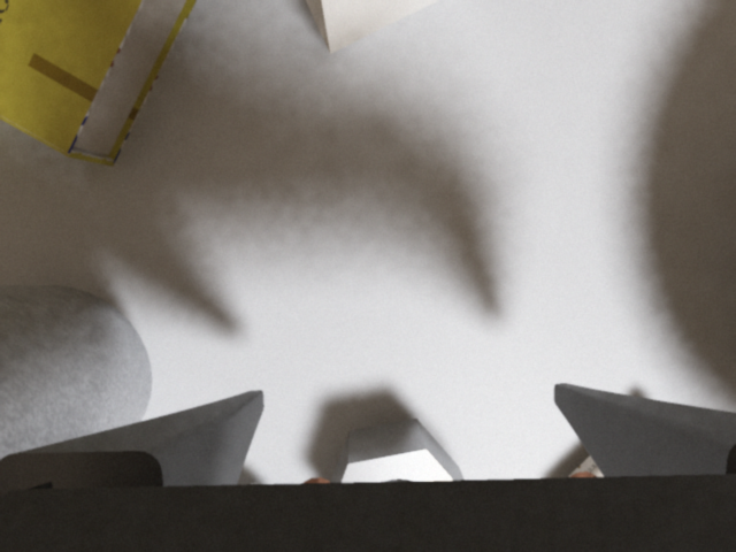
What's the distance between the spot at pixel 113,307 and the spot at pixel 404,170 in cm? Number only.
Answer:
9.9
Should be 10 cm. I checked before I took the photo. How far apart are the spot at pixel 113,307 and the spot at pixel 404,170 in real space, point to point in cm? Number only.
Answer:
10
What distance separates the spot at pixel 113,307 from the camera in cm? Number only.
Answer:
14
